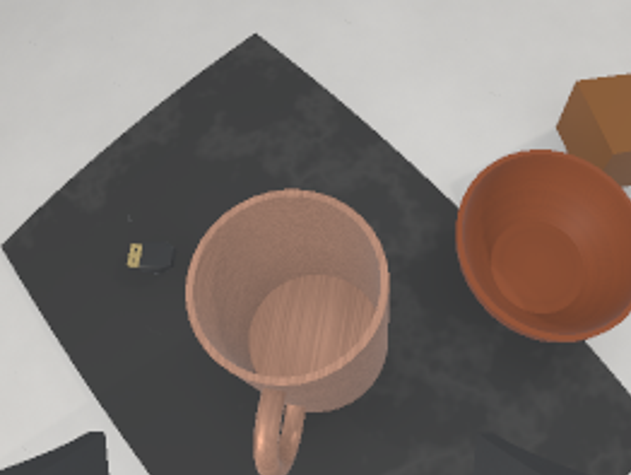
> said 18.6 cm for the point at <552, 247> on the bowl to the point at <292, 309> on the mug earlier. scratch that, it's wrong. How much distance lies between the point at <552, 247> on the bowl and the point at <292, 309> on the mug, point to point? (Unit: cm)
15.2
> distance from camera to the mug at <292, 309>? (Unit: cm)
31.4
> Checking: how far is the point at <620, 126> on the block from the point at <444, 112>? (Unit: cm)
11.2
